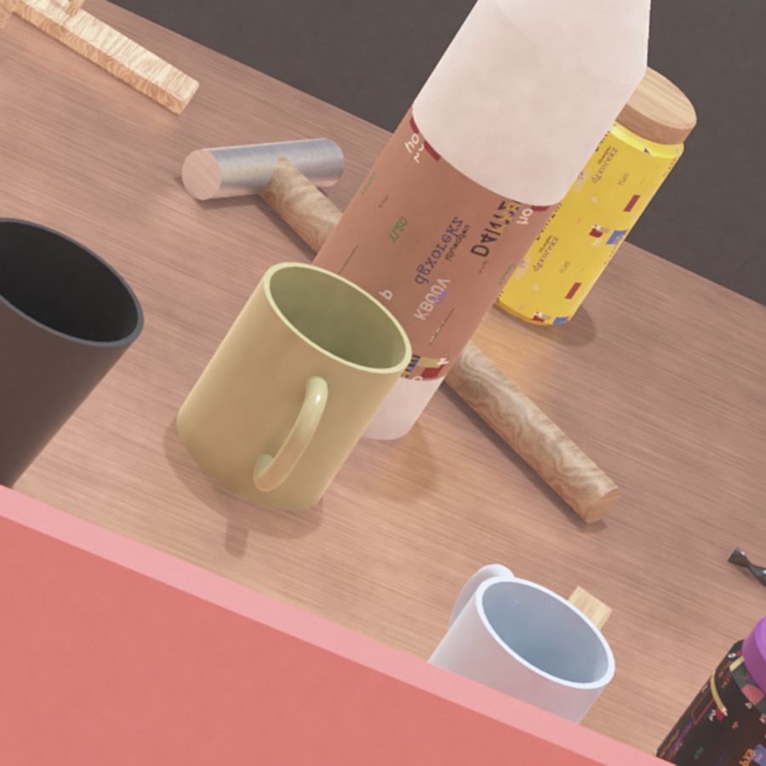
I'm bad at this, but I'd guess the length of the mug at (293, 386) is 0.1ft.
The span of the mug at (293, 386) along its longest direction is 0.4ft.
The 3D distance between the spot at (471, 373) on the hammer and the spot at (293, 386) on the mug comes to 0.7ft.
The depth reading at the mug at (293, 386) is 6.3ft.
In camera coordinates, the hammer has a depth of 7ft.
